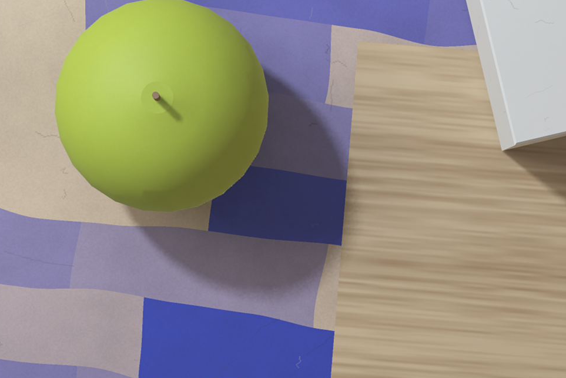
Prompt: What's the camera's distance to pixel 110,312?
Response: 73.7 centimeters.

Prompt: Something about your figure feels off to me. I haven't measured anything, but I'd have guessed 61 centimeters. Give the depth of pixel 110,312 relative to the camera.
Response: 73.7 centimeters.

